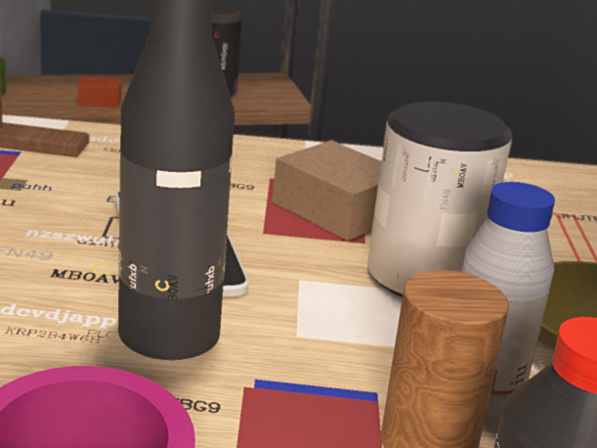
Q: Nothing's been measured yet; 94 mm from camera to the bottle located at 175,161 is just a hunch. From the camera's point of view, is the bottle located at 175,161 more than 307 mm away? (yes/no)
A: yes
